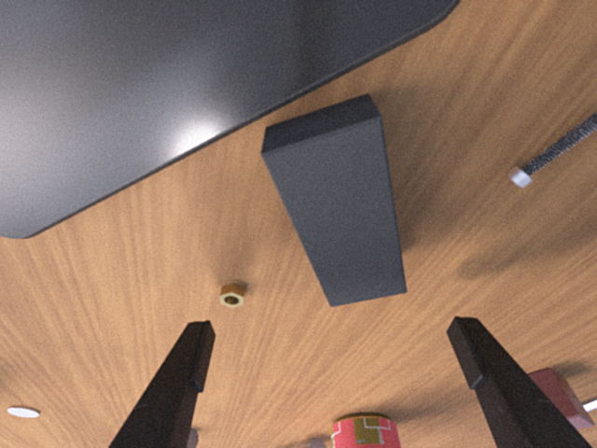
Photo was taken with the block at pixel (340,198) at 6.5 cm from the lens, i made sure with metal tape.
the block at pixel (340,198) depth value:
6.5 cm
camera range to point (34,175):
6.9 cm
